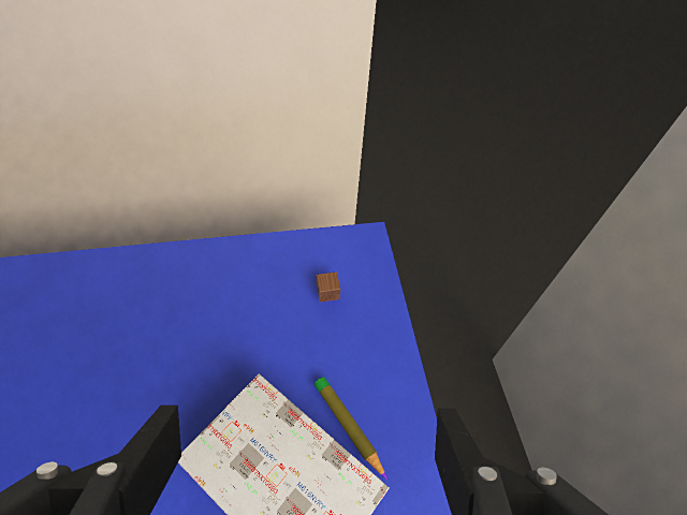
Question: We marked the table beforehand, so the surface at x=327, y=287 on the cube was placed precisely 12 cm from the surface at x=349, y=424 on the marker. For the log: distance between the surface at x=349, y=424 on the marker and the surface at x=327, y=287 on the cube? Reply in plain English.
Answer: 12 cm

